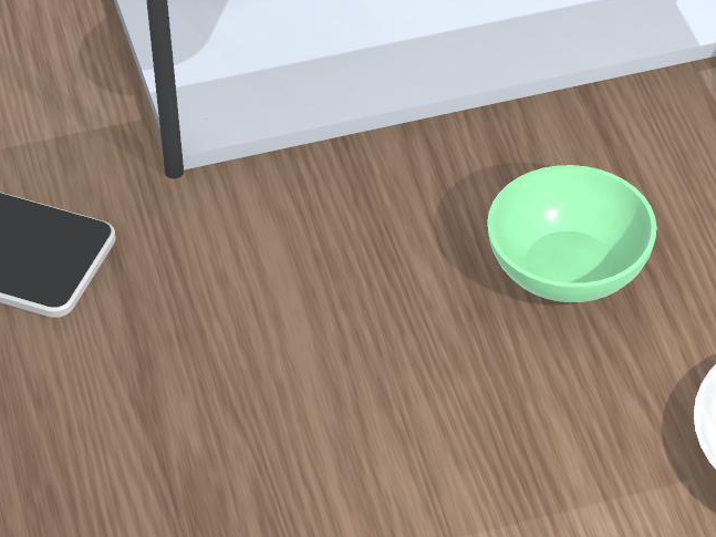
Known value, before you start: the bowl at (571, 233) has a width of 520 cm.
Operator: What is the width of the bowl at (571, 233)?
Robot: That 520 cm doesn't fit this picture. I'd estimate 10 cm.
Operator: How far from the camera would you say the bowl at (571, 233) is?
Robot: about 146 cm
